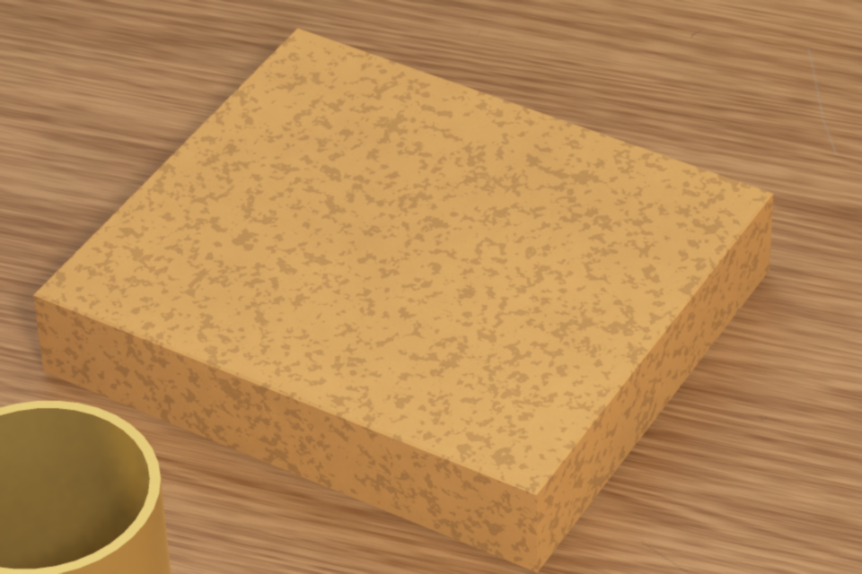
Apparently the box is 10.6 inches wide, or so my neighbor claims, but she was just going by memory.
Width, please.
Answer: 7.4 inches.
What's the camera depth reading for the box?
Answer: 43.1 inches.
